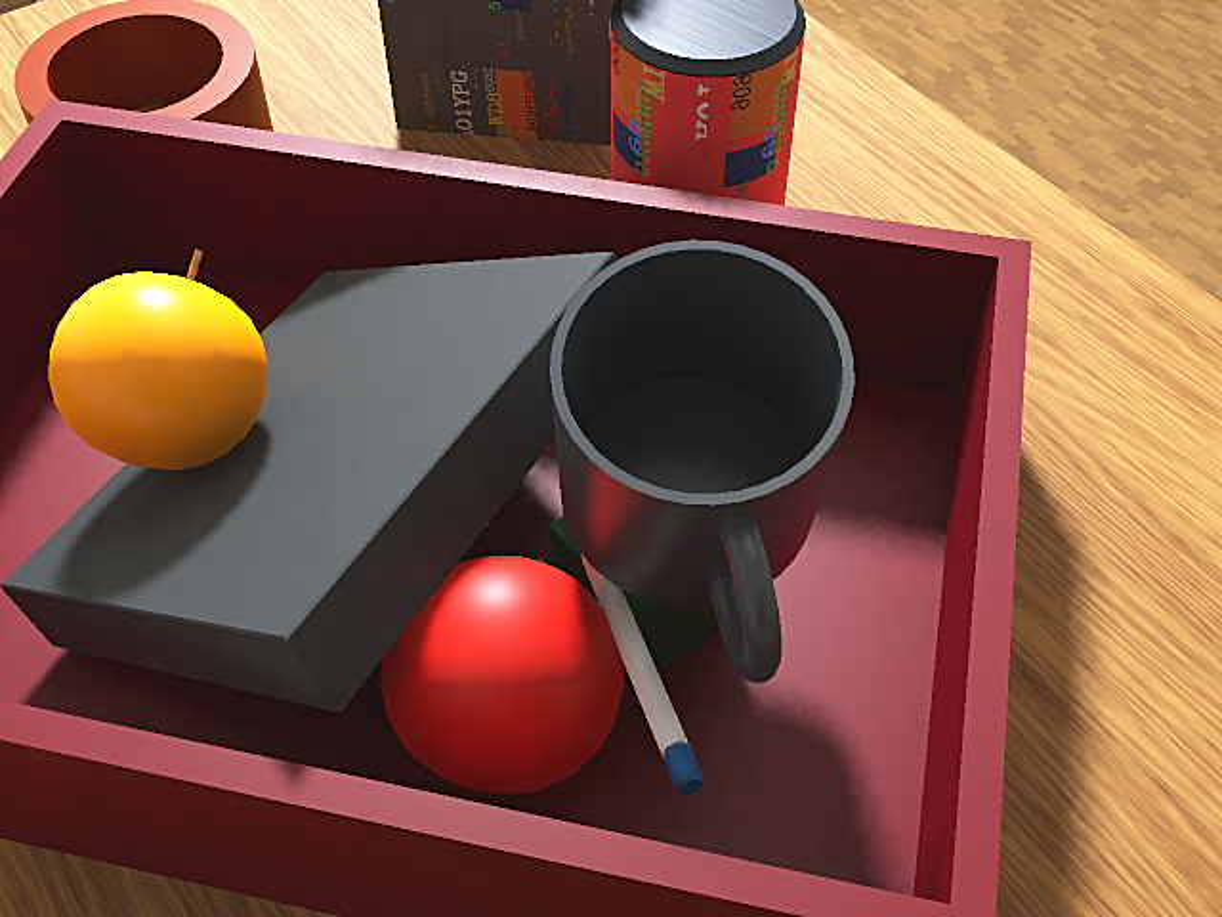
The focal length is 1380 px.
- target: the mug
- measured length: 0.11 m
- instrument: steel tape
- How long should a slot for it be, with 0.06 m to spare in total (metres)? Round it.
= 0.17
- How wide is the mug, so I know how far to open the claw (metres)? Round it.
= 0.08
